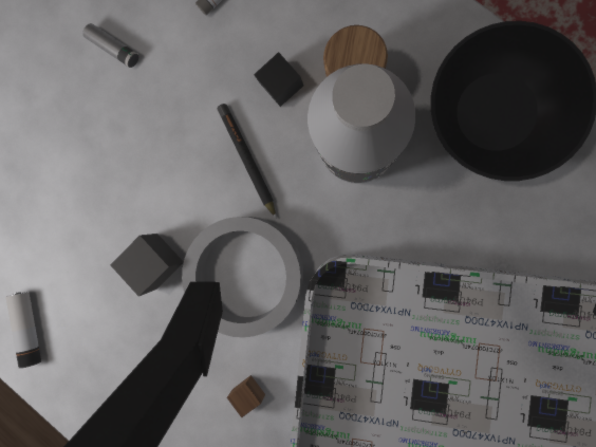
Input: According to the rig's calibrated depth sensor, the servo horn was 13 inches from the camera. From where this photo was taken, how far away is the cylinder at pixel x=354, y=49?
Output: 13 inches.
